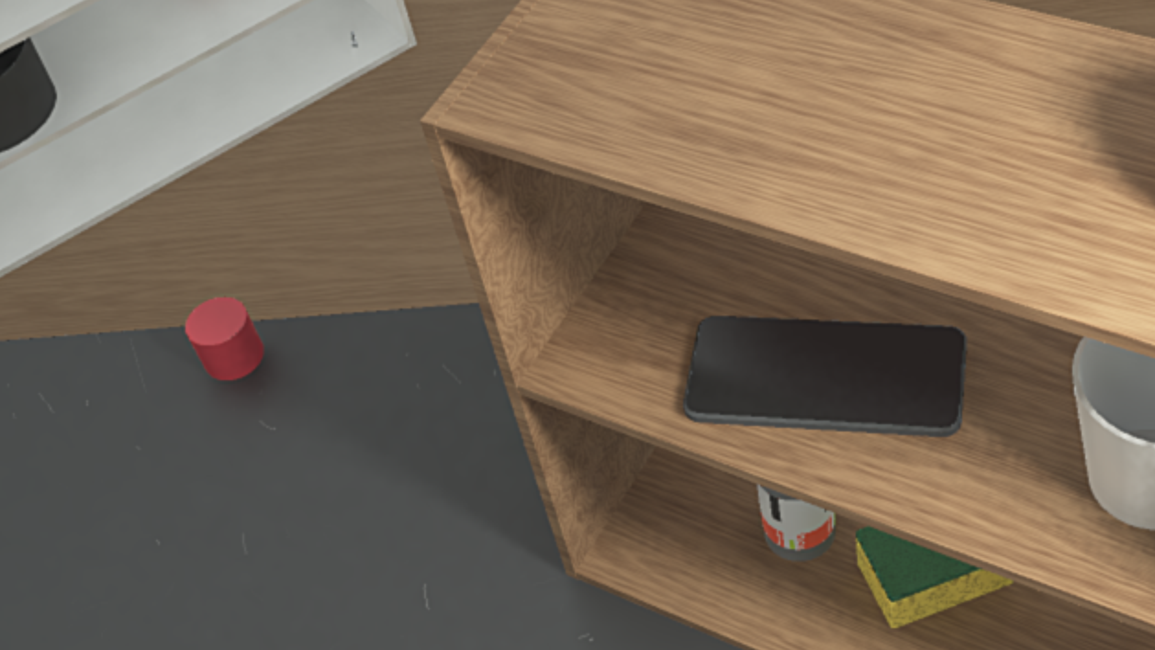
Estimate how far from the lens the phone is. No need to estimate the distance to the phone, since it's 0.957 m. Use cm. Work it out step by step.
Distance ≈ 95.7 cm (as stated)
There's nothing to calculate: the depth is 95.7 cm.
